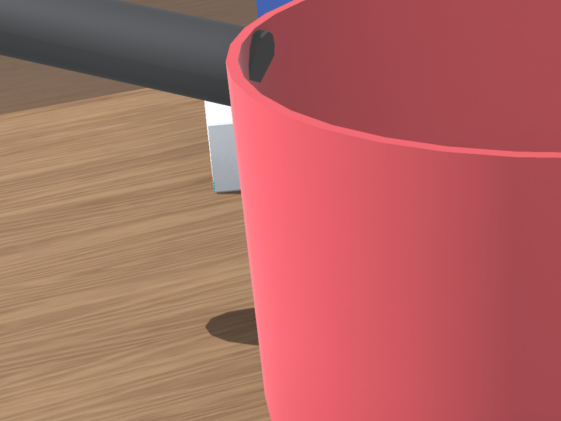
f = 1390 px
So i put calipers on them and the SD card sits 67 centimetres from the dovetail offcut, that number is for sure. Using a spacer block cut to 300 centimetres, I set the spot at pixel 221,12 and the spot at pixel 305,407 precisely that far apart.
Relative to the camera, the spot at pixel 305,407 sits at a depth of 25 centimetres.
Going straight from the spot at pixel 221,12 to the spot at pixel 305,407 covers 300 centimetres.
